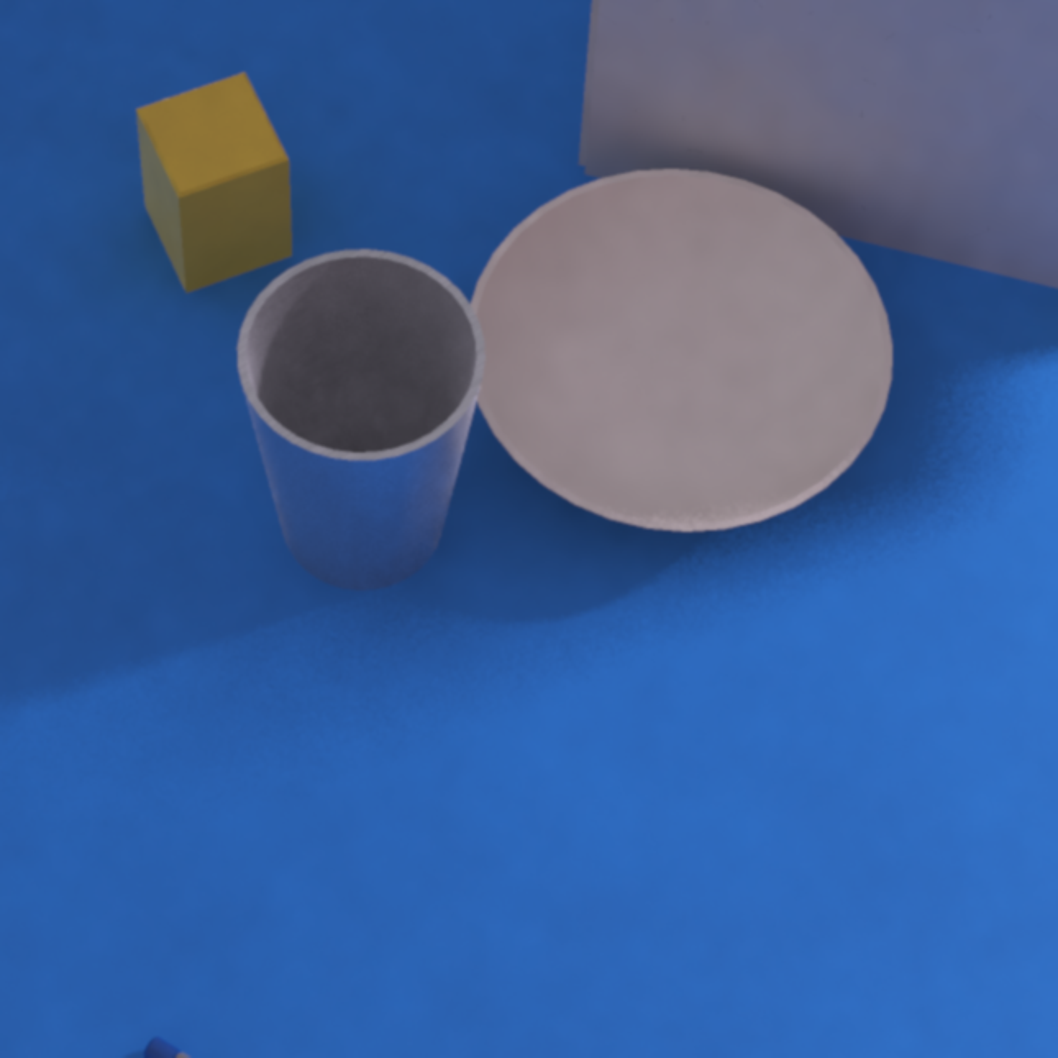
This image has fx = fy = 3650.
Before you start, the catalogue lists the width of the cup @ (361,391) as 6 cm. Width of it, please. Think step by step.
True size: about 6.0 cm, as given
So the width is 6.0 cm.
